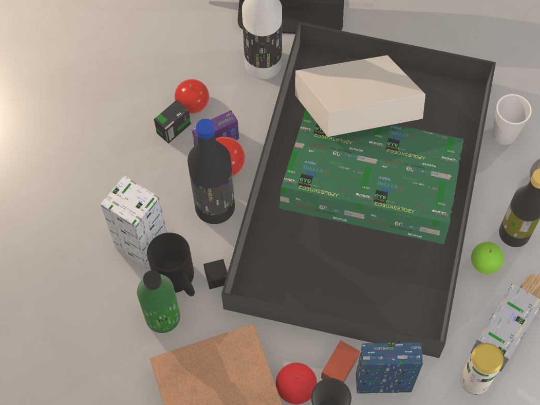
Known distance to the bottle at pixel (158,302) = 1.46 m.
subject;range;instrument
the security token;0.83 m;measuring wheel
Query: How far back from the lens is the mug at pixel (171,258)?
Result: 1.61 m
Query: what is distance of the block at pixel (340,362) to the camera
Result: 1.51 m
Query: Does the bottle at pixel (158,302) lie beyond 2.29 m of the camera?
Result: no
